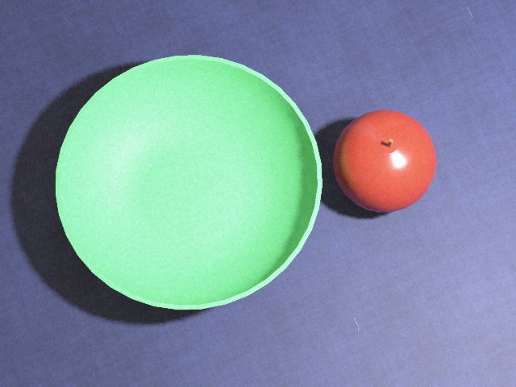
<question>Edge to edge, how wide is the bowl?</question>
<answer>17.8 cm.</answer>
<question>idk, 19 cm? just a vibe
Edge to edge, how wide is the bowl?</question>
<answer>17.8 cm.</answer>
